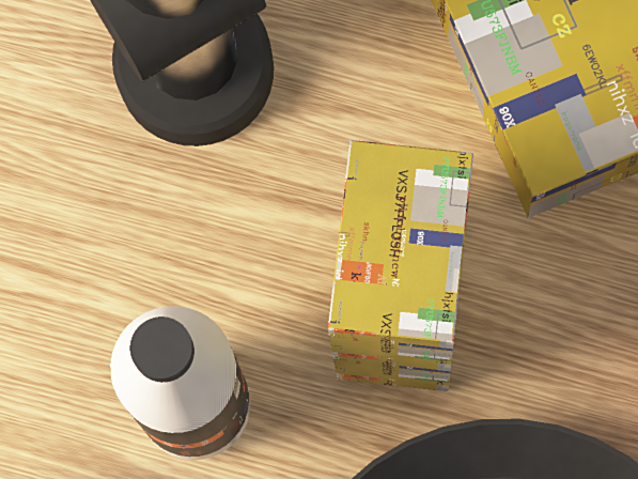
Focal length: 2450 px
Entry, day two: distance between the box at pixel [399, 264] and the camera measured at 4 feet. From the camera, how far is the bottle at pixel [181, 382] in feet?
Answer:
4
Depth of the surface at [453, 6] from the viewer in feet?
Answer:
4.5
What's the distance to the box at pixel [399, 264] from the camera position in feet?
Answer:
4
